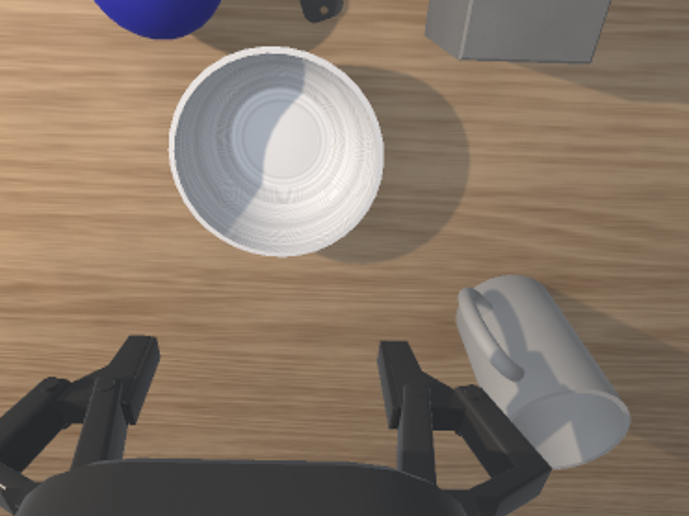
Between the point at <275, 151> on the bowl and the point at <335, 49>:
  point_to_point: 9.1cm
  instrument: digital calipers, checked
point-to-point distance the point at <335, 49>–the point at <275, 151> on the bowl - 9.1cm.
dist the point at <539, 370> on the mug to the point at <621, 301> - 18.9cm.
